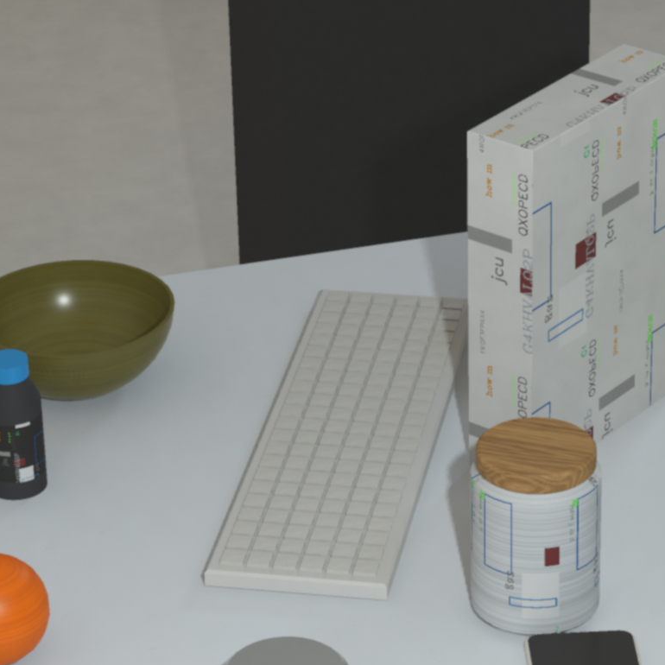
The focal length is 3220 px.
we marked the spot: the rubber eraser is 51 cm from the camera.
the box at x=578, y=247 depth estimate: 232 cm
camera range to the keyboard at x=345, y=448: 240 cm
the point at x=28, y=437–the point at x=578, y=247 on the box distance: 42 cm
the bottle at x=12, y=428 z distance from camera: 235 cm
